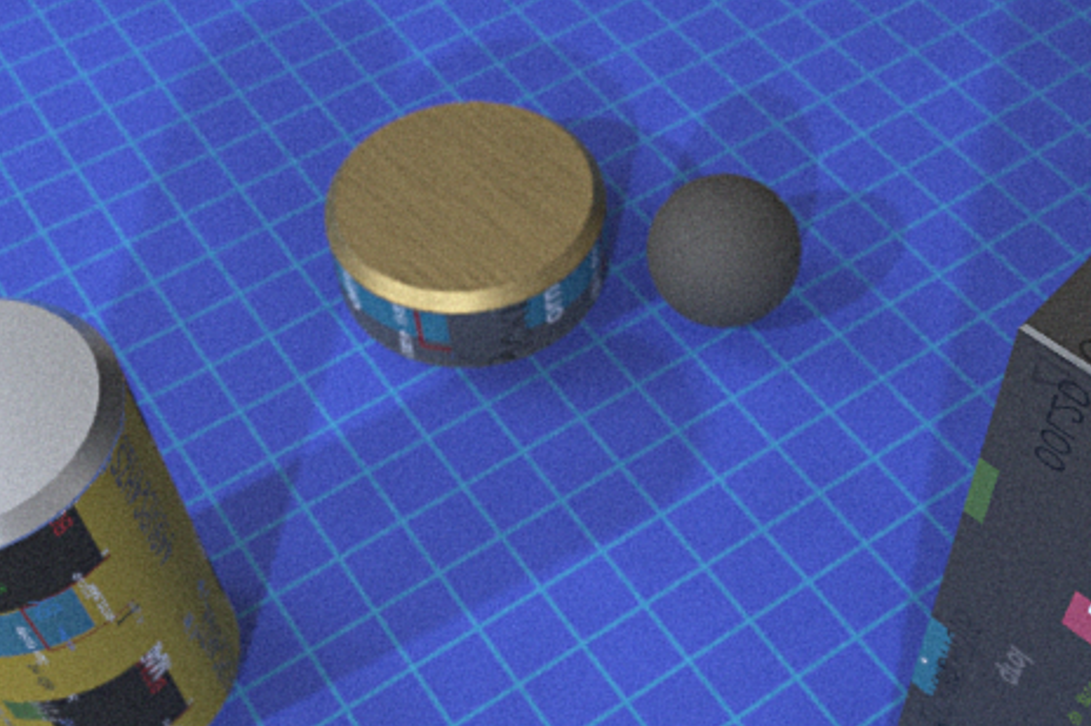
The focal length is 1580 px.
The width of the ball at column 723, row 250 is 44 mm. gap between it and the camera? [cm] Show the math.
Physical span: about 4.4 cm (from the question)
Edges: (647, 251), (800, 251)
Span in the image = 800 - 647 = 153 px
Depth = focal length * physical span / span in the image = 1580 * 4.4 / 153 = 45.4 cm
